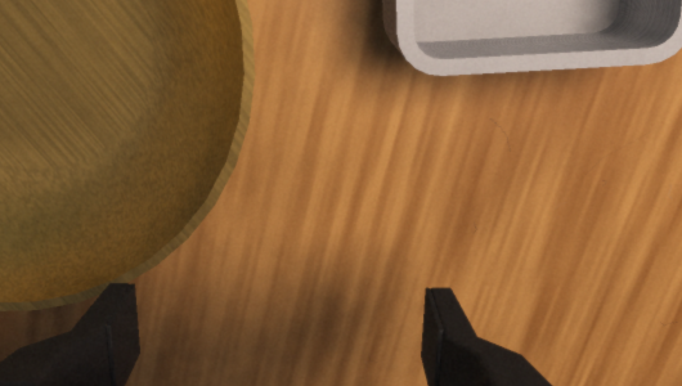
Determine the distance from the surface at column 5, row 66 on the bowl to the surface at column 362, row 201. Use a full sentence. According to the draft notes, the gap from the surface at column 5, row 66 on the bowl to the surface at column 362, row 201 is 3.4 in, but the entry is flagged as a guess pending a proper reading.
Taking depth into account, the surface at column 5, row 66 on the bowl and the surface at column 362, row 201 are 5 in apart.
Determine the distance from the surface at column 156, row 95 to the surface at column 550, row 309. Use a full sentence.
A straight line from the surface at column 156, row 95 to the surface at column 550, row 309 would be 6.4 in long.
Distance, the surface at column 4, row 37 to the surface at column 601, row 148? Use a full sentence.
Going straight from the surface at column 4, row 37 to the surface at column 601, row 148 covers 8 in.
